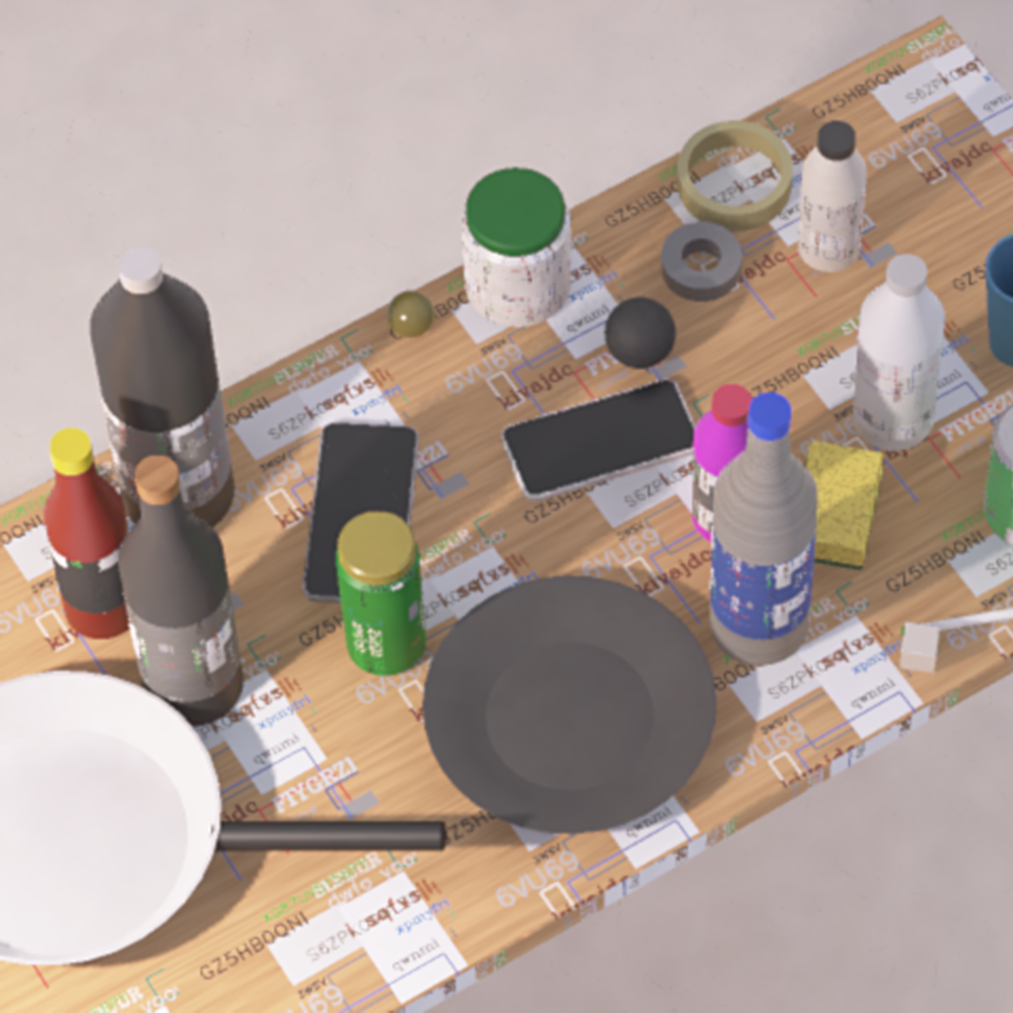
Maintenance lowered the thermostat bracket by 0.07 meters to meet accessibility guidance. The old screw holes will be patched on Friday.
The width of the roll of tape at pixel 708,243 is 0.06 meters.
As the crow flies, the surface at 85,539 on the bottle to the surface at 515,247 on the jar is 0.42 meters.
